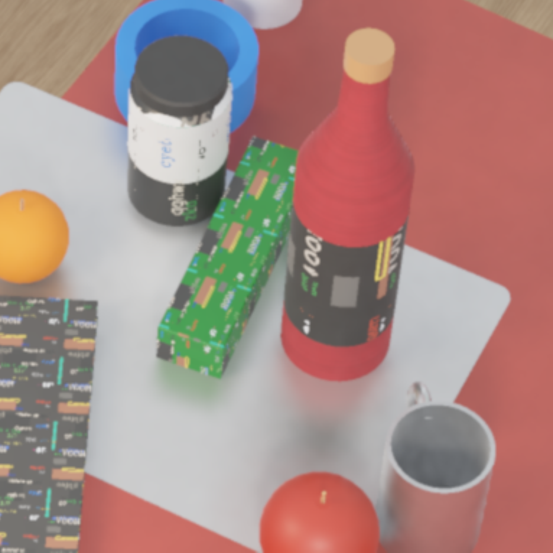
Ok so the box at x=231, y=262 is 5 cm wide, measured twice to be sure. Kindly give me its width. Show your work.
Physical size ≈ 5.0 cm (your figure)
So the width is 5.0 cm.
